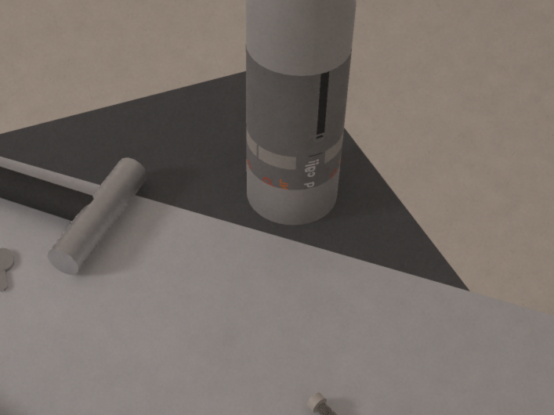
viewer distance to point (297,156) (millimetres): 653
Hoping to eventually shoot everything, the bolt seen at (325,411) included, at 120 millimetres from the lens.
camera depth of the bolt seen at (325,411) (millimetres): 576
